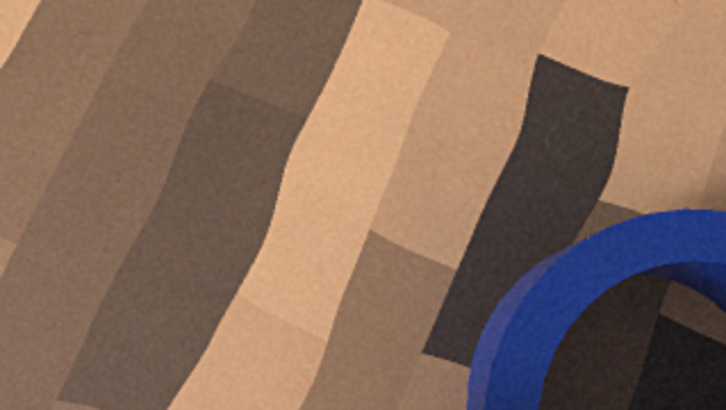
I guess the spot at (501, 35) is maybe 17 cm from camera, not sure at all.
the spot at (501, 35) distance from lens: 22 cm.
